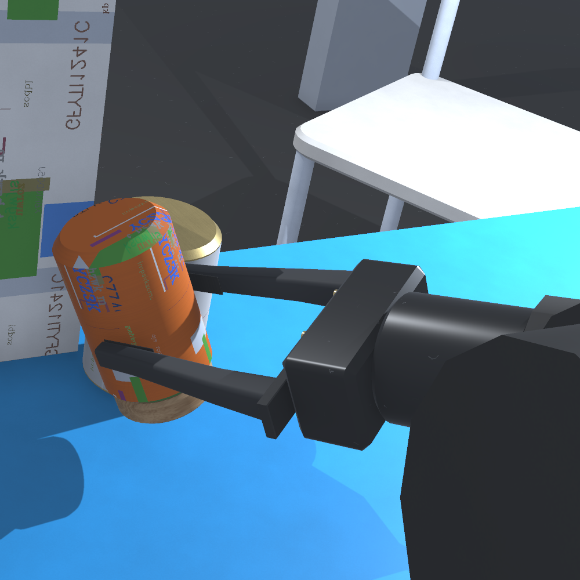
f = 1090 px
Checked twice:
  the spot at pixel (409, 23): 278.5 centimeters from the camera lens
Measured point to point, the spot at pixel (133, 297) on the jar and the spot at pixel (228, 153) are 194.6 centimeters apart.
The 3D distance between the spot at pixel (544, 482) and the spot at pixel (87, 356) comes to 48.2 centimeters.
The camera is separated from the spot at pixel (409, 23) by 278.5 centimeters.
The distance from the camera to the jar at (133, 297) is 55.4 centimeters.
